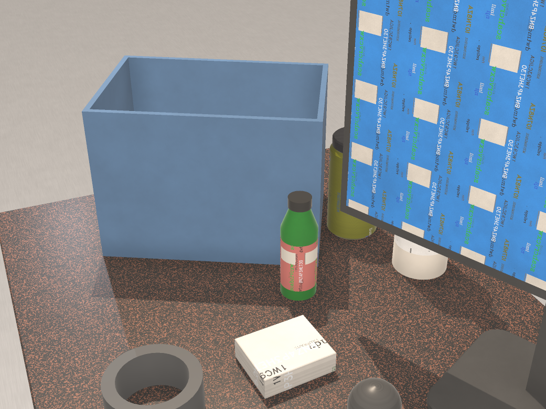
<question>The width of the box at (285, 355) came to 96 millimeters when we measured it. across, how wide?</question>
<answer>96 millimeters.</answer>
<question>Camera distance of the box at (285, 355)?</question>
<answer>About 842 millimeters.</answer>
